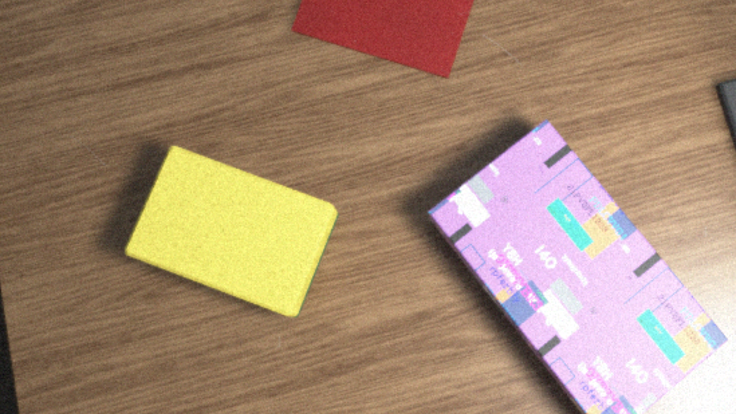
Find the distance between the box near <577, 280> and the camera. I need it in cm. Close to 68.7 centimeters.
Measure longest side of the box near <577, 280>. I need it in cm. Estimated 17 centimeters.
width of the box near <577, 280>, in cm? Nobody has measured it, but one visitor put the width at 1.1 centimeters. Close to 9.3 centimeters.
